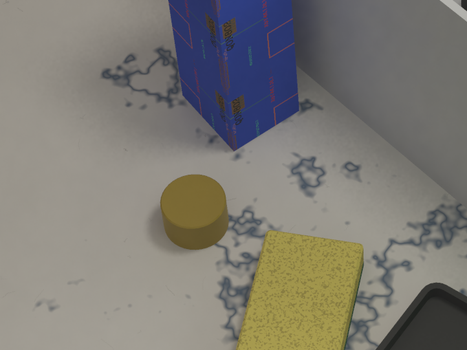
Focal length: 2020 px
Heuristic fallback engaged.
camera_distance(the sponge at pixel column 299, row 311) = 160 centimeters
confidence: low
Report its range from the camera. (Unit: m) 1.45 m
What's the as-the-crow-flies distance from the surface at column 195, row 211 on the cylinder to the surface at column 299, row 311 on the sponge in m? 0.12 m
